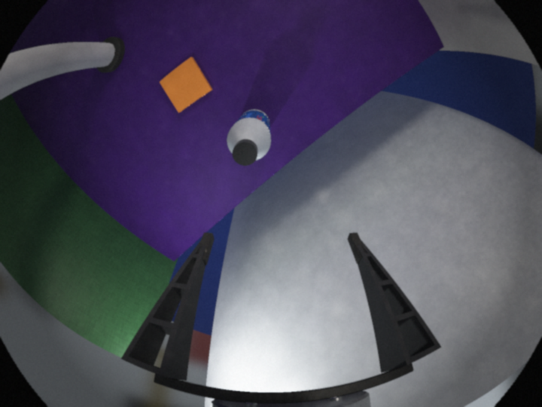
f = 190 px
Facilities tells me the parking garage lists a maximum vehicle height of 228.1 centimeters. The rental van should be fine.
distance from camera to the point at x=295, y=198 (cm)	75
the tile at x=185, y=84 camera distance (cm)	29.2
